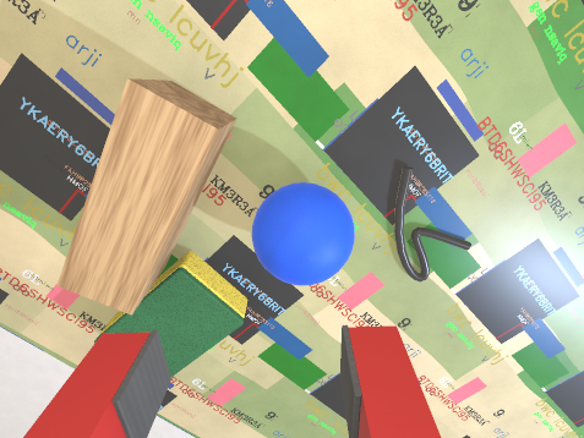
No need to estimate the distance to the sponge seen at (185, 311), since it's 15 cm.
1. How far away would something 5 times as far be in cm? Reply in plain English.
It works out to 75 cm.
